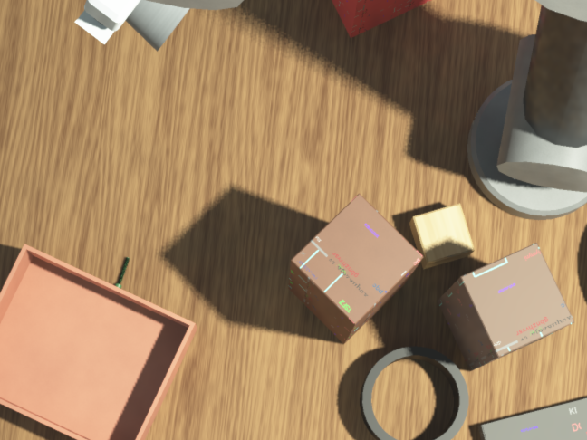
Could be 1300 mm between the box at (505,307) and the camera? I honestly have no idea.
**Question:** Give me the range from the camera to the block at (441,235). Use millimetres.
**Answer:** Estimated at 1520 mm.

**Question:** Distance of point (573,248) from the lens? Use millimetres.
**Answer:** 1564 mm.

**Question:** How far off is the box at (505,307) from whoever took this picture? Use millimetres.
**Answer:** Estimated at 1359 mm.

